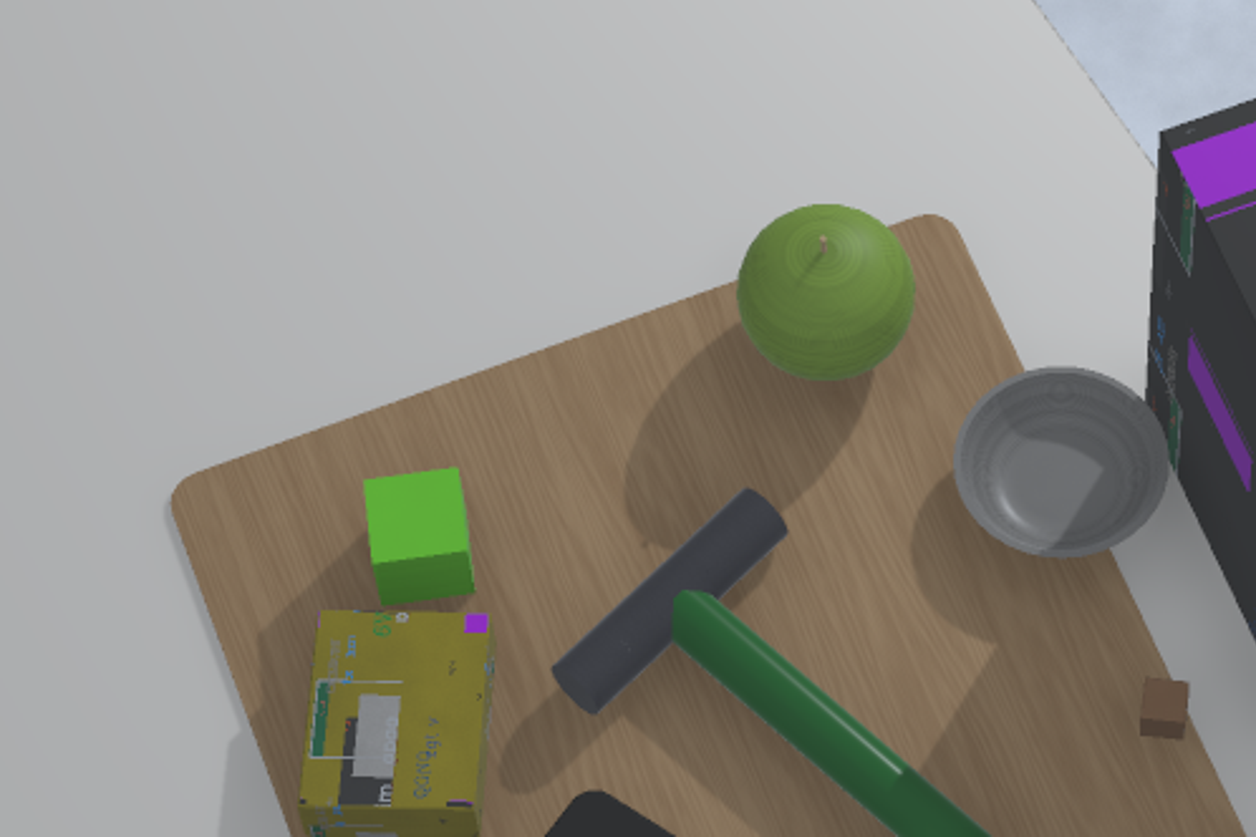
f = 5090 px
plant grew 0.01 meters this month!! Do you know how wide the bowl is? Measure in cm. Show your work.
Distance ≈ 211.1 cm
Edges: (954, 461), (1168, 461)
Apparent size = 1168 - 954 = 214 px
Physical size = distance × apparent size / focal length = 211.1 × 214 / 5090 = 8.9 cm
